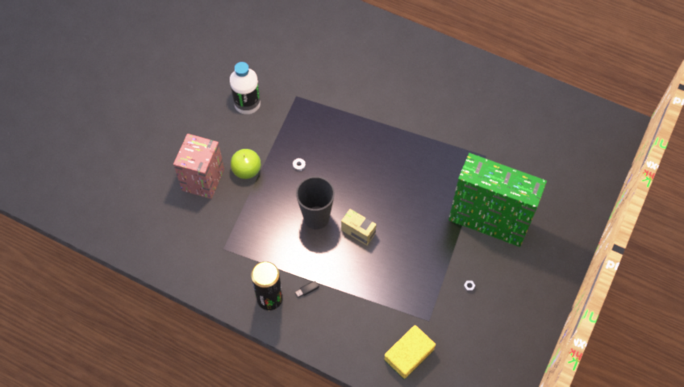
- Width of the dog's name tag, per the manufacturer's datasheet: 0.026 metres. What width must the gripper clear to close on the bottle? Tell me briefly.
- 0.06 metres or so.
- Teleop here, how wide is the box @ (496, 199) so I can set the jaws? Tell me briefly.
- Looks like 0.16 metres.
